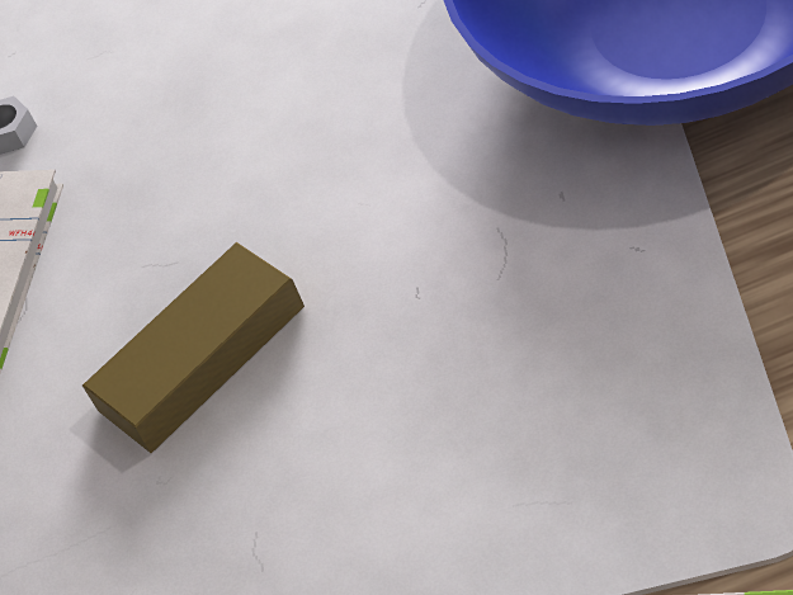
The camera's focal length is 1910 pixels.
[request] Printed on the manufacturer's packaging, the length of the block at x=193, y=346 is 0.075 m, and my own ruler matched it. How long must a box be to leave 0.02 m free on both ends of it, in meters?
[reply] 0.115 m.
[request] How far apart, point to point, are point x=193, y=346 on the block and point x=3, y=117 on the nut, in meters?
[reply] Roughly 0.165 m.
